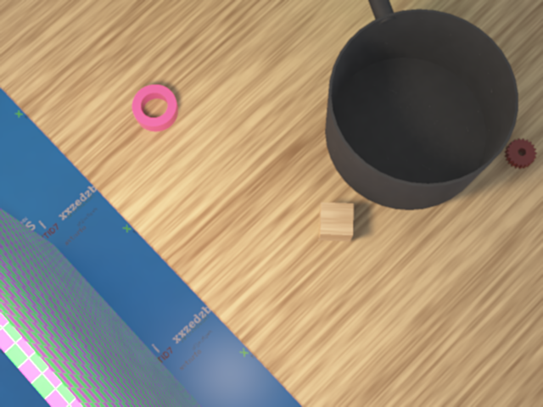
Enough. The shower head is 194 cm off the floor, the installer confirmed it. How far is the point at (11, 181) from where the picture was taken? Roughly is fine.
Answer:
The point at (11, 181) has a depth from the camera of 183 cm.
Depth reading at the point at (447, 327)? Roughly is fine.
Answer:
Seen from the camera, the point at (447, 327) lies at a depth of 87 cm.
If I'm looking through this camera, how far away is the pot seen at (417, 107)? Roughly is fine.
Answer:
In camera coordinates, the pot seen at (417, 107) has a depth of 94 cm.
